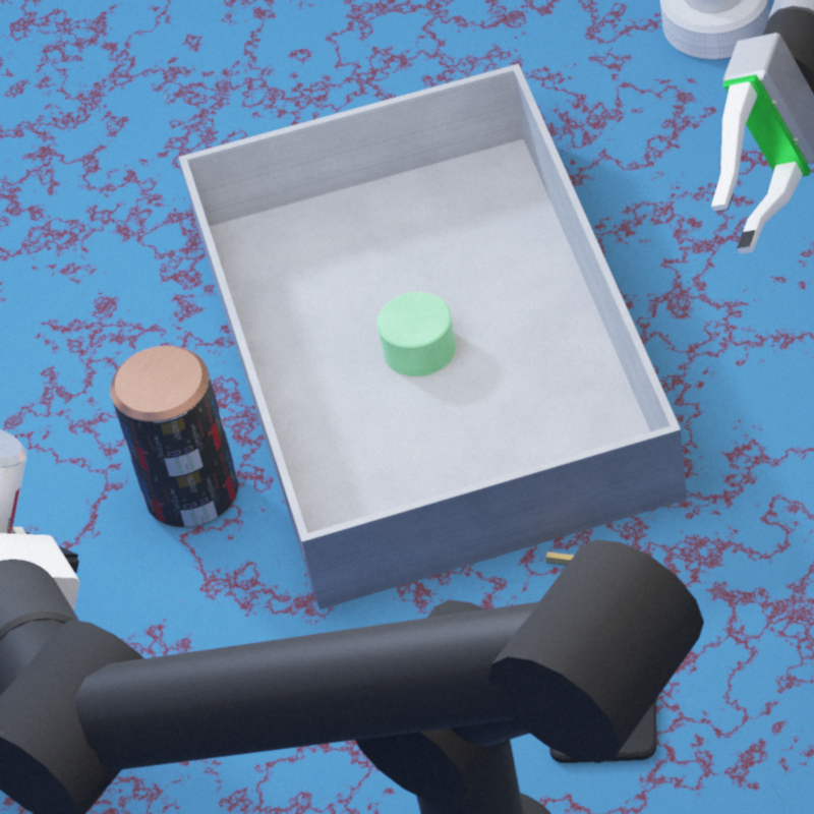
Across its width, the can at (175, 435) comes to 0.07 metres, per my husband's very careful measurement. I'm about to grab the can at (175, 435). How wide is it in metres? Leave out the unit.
0.07
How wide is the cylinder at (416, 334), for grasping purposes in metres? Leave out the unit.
0.06
